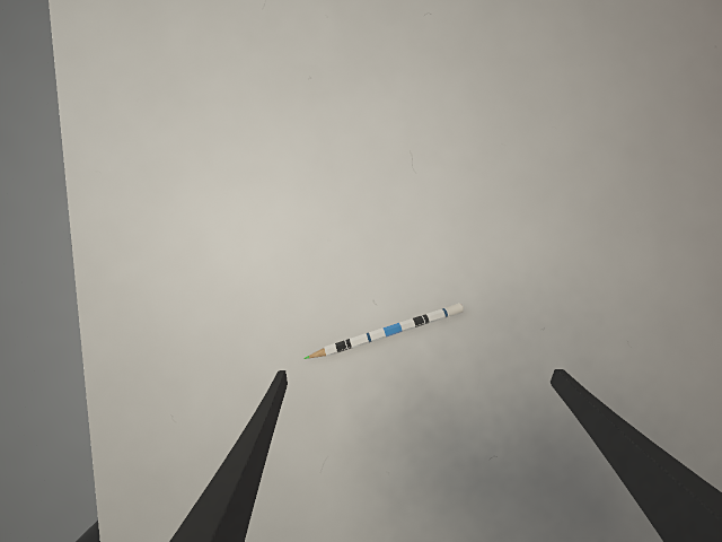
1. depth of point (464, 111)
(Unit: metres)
0.227
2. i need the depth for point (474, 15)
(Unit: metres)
0.231
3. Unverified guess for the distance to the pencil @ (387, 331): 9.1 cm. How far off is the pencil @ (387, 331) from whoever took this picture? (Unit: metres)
0.207
